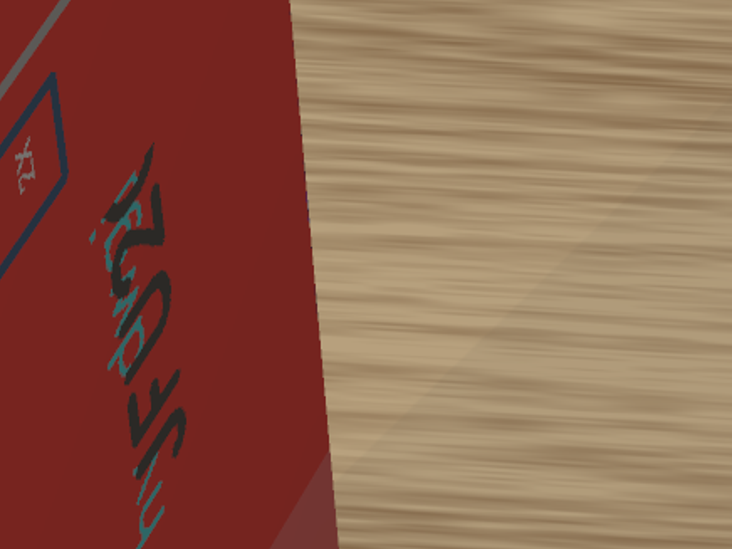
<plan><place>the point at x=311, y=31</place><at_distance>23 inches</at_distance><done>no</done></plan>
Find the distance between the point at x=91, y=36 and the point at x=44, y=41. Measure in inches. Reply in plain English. Around 0.4 inches.
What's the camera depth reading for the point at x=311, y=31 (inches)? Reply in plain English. That's 26.4 inches.
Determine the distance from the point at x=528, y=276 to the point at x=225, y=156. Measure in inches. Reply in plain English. 6 inches or so.
